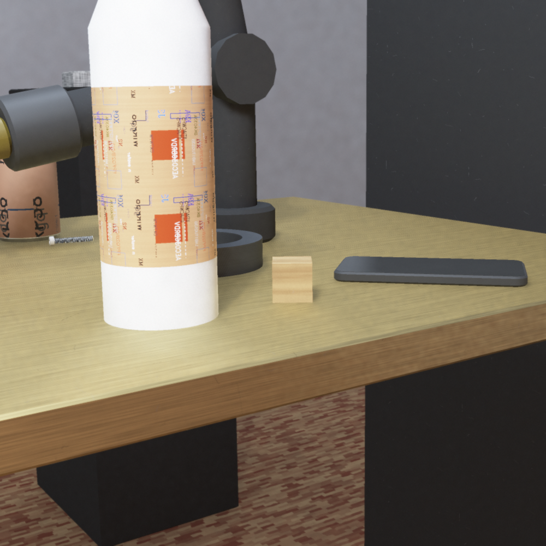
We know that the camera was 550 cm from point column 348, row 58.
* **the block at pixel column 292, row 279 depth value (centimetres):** 82.3
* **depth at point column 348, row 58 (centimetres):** 550
